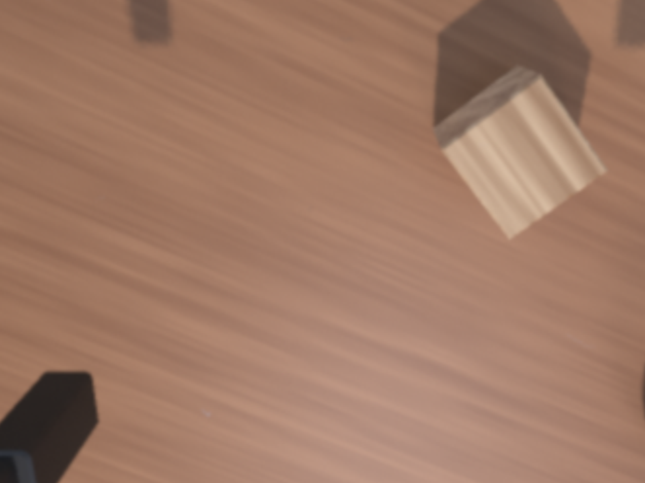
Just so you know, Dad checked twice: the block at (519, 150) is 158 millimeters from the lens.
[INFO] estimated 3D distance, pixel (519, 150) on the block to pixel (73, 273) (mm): 144
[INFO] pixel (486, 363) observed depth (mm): 213
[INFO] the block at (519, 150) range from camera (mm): 158
